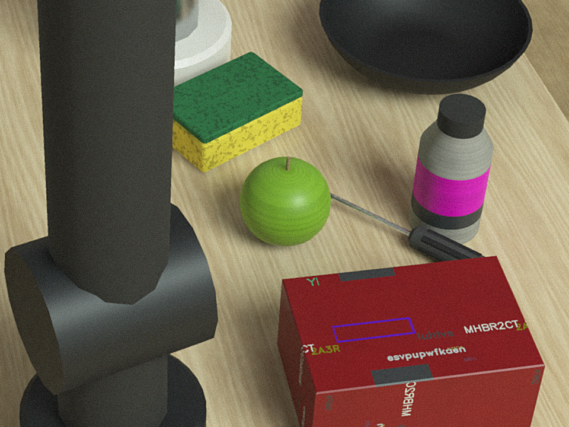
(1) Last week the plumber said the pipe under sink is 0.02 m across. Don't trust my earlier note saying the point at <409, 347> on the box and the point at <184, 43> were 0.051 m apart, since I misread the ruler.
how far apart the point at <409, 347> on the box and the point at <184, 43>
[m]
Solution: 0.346 m
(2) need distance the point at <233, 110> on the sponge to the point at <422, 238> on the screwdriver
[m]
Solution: 0.165 m
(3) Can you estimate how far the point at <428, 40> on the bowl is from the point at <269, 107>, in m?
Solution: 0.178 m
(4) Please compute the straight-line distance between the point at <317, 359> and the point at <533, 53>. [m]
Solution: 1.428 m
